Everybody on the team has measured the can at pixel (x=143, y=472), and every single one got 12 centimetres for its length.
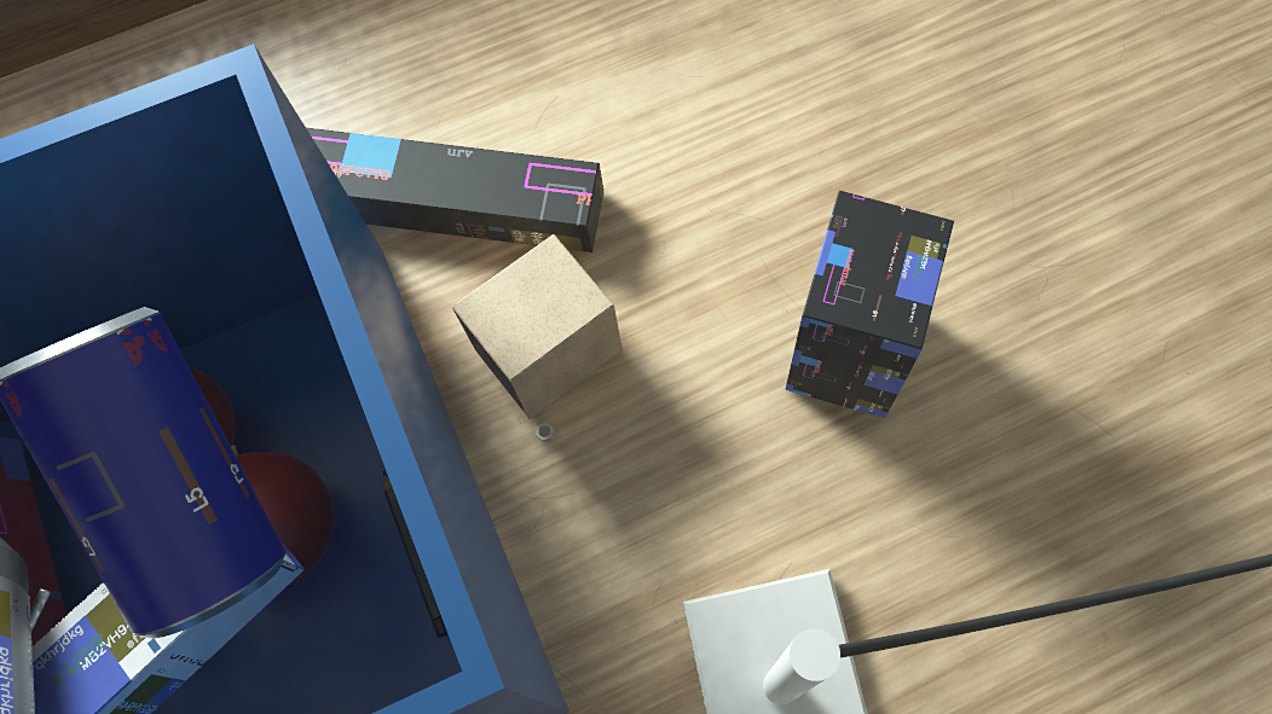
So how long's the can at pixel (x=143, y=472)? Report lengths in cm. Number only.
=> 12
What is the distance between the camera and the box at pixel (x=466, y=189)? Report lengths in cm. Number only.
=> 68.4
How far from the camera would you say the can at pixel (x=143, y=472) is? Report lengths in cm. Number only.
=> 44.2
